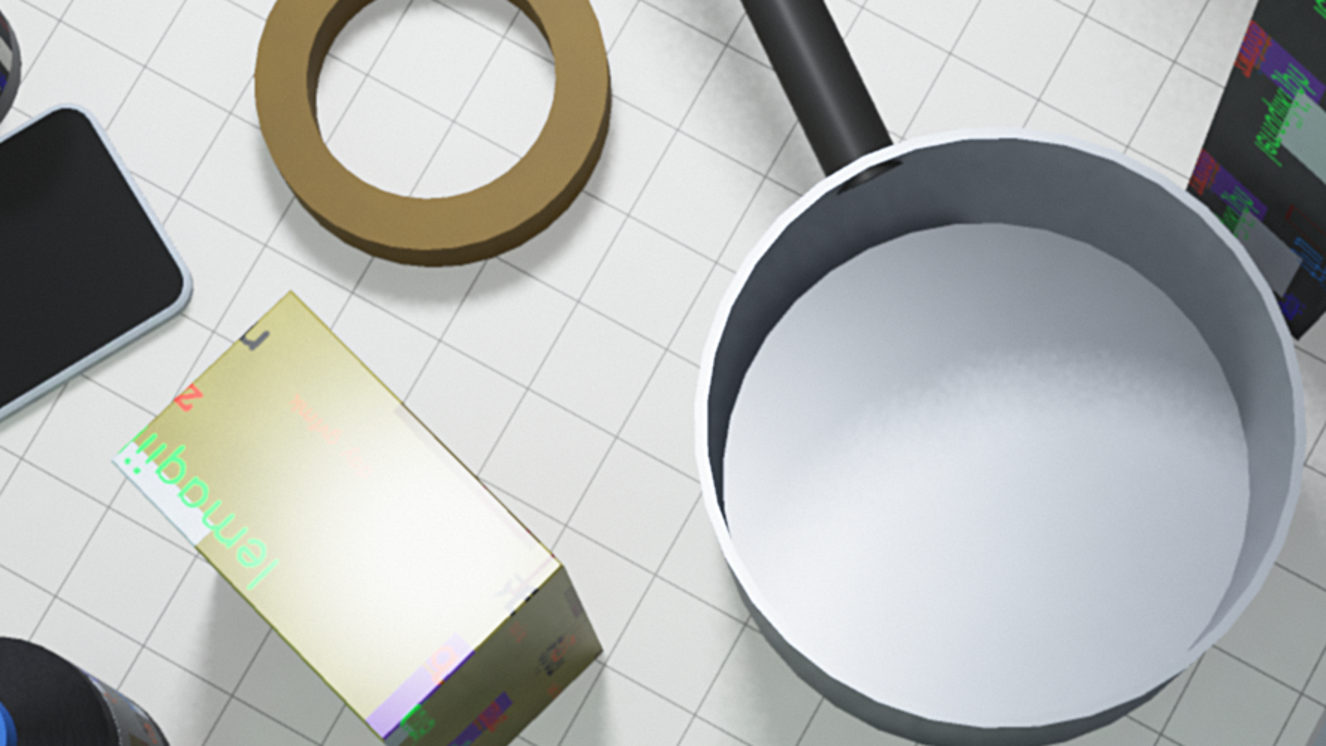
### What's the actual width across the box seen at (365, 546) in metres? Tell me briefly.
0.064 m or so.

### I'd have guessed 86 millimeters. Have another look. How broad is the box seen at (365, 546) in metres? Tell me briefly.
About 0.064 m across.

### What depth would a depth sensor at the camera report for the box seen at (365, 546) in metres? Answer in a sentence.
Its depth is about 0.94 m.

